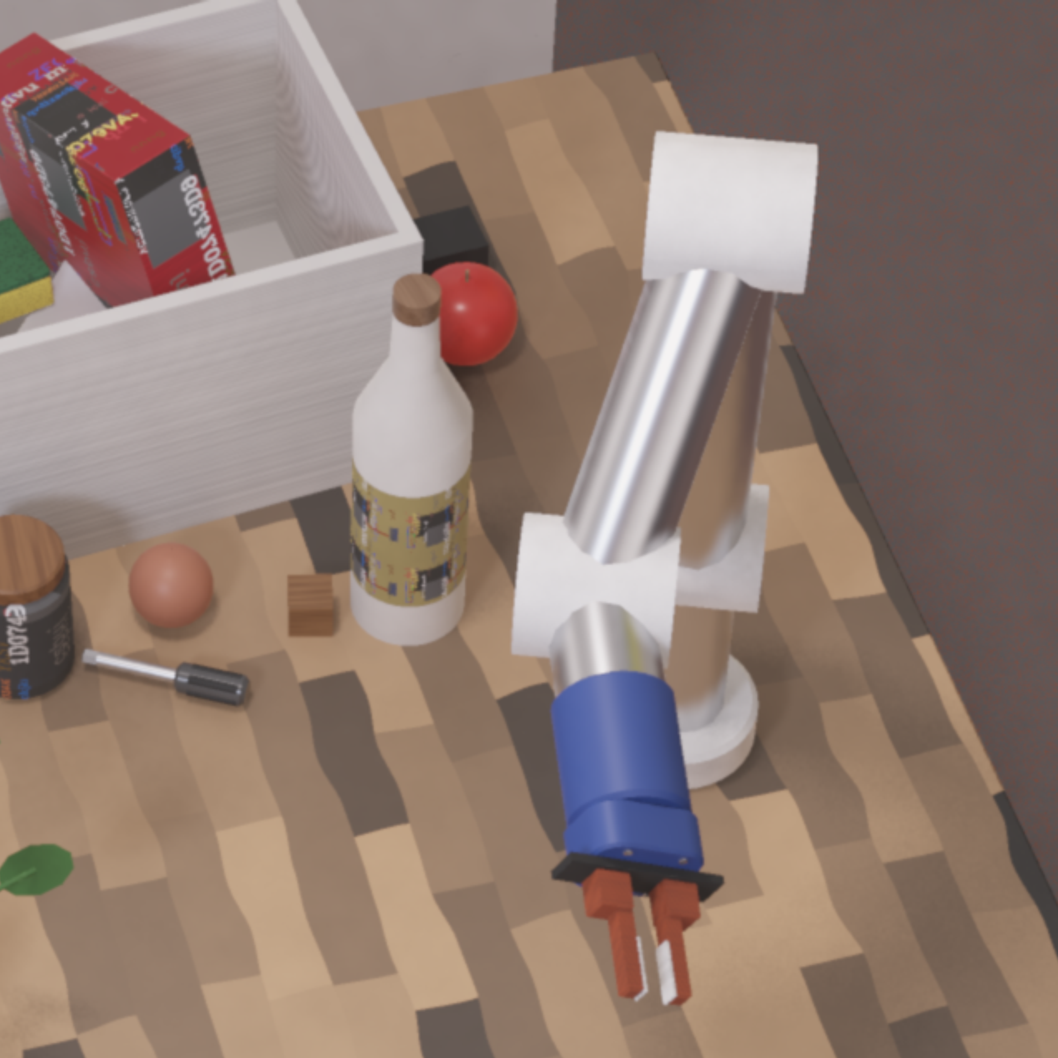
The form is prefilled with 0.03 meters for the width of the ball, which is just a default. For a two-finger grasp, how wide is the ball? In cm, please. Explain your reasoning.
Distance from the camera ≈ 306.3 cm
Opposite edges: (128, 585), (213, 585)
Size in the image = 213 − 128 = 85 px
Focal length ≈ 4660 px
True size = distance from the camera × size in the image / focal length = 306.3 × 85 / 4660 = 5.6 cm
